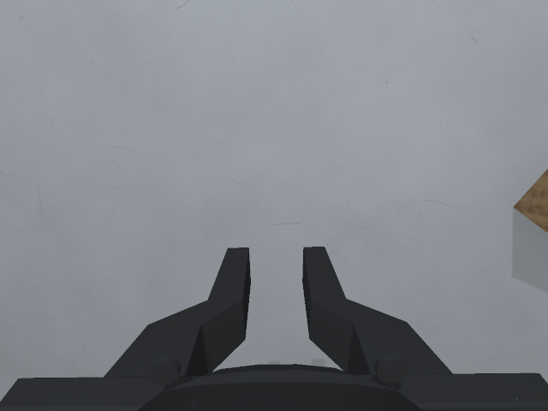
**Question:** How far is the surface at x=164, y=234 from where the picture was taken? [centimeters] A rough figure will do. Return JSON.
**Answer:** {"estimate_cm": 18}

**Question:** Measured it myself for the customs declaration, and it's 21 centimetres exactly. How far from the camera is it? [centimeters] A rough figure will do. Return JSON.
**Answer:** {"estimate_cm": 21}

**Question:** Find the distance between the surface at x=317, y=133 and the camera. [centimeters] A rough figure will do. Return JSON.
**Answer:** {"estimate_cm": 18}

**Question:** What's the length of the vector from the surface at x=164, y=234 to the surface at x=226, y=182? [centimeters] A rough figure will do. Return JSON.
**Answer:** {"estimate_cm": 6}

